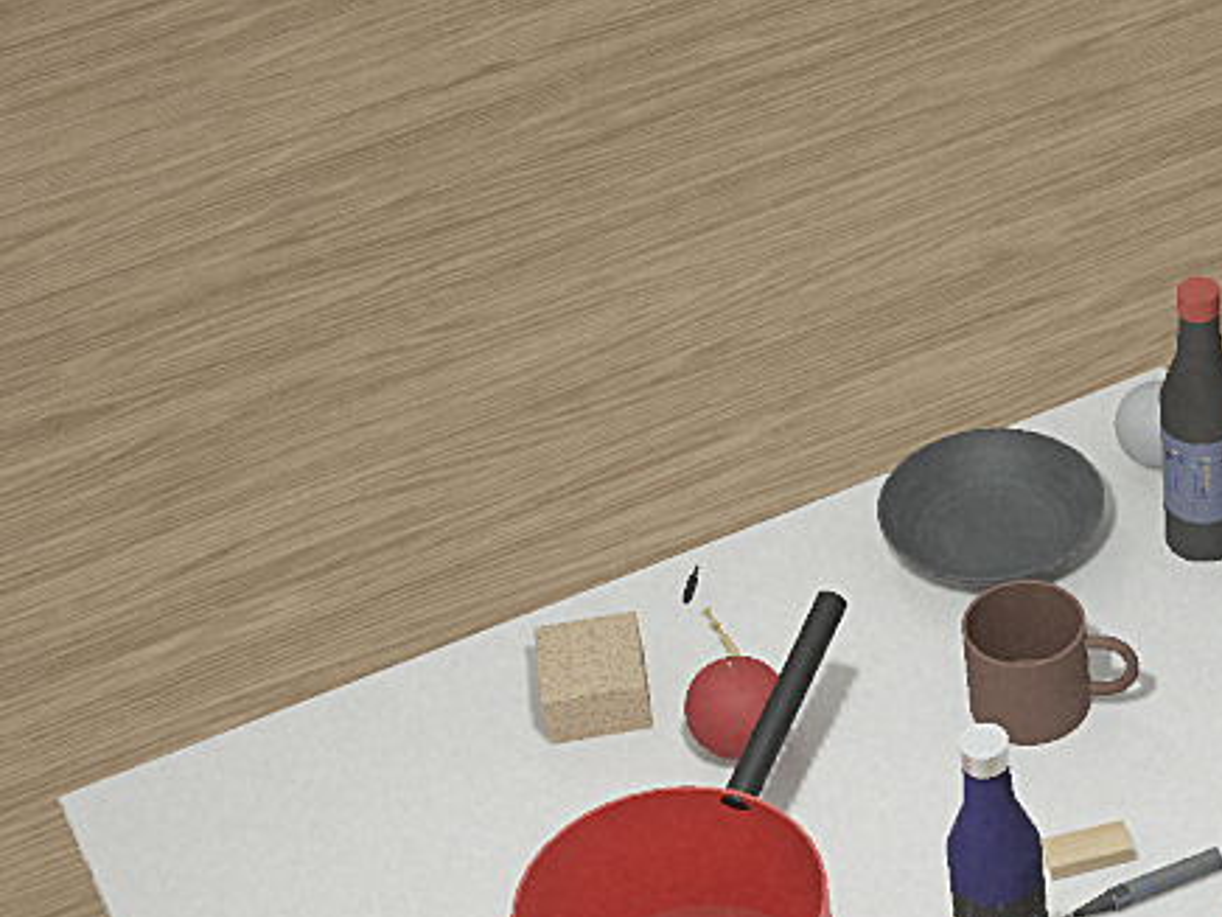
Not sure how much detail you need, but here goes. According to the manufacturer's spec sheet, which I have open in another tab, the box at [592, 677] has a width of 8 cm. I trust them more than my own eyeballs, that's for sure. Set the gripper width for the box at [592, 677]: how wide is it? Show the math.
Real size: about 8.0 cm (from the question)
So the width is 8.0 cm.
